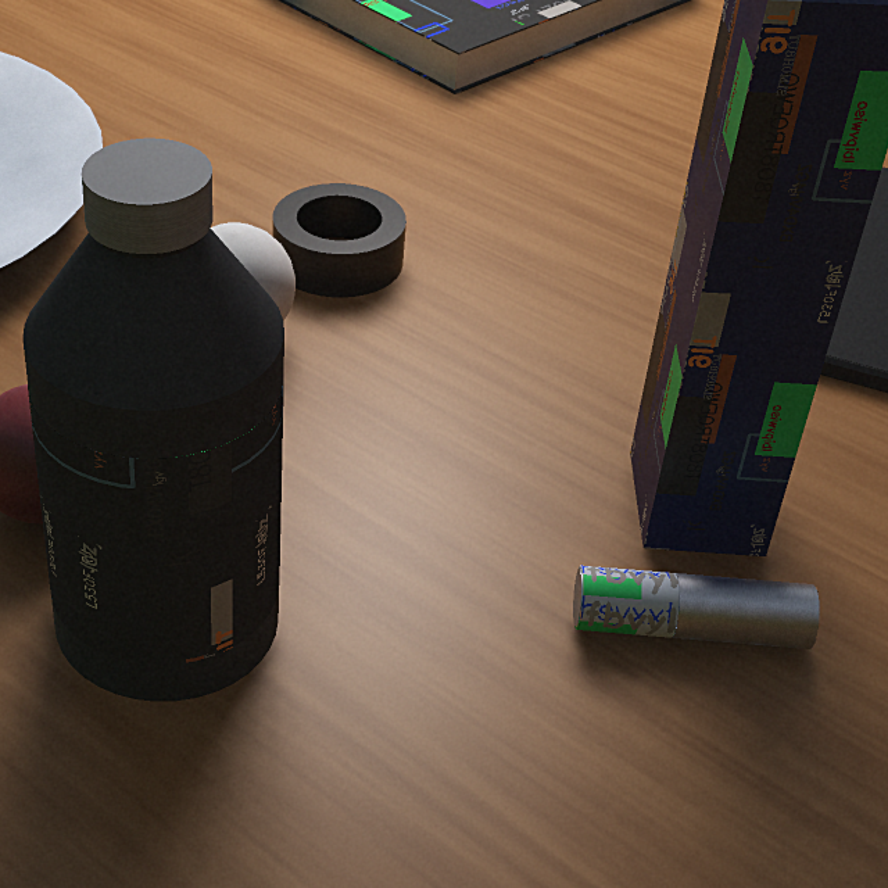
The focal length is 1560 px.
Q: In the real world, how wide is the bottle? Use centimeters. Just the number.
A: 6.2
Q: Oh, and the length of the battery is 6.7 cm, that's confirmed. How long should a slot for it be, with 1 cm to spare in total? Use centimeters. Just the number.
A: 7.7
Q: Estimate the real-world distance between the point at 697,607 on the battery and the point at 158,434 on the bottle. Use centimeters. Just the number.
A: 16.7
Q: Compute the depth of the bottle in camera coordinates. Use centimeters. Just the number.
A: 36.8
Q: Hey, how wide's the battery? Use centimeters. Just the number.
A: 1.7
